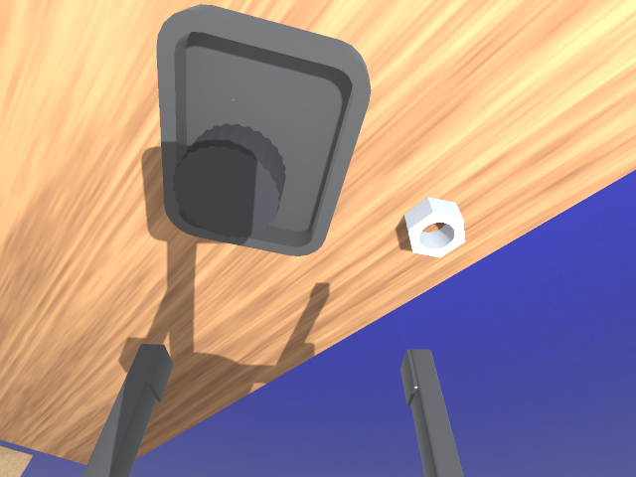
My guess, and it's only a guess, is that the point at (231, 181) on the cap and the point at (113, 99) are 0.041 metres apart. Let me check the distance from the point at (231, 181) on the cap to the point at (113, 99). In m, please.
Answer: 0.079 metres or so.
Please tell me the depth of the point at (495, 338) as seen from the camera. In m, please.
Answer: Depth: 1.483 metres.
